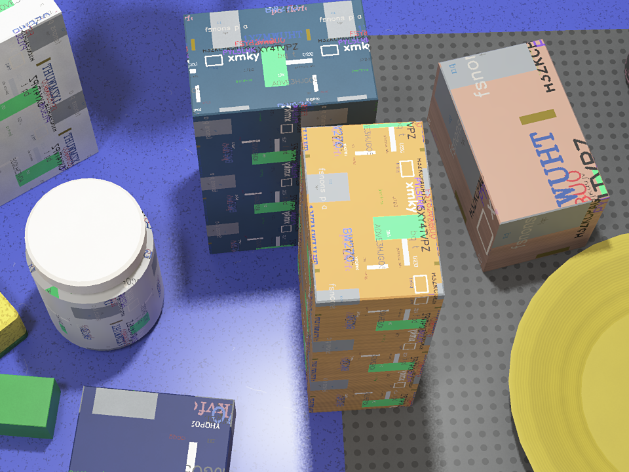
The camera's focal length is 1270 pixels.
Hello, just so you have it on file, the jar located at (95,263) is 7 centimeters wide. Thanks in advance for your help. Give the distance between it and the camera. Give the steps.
Real size ≈ 7.0 cm (given)
Opposite edges: (37, 287), (153, 241)
Apparent size = √((153 − 37)² + (287 − 241)²) = 125 px
Depth = focal length × real size ÷ apparent size = 1270 × 7.0 ÷ 125 = 71.1 cm
